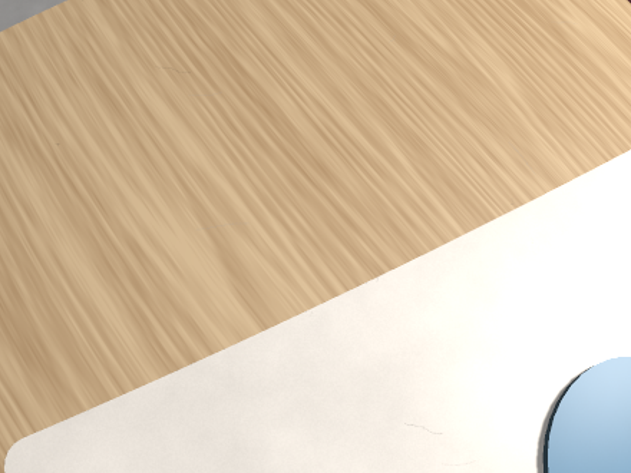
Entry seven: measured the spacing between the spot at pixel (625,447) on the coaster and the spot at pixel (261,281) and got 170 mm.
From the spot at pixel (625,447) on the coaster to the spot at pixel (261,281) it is 170 mm.
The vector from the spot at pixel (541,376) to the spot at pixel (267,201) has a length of 138 mm.
